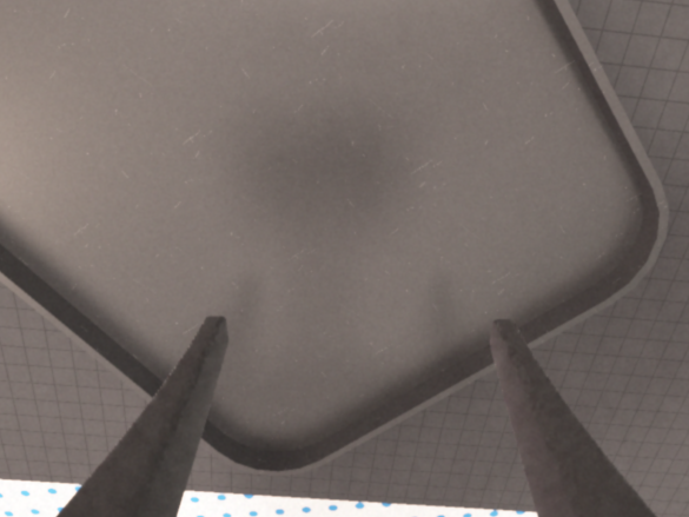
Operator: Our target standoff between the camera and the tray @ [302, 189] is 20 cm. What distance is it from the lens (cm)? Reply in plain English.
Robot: Estimated at 22.5 cm.
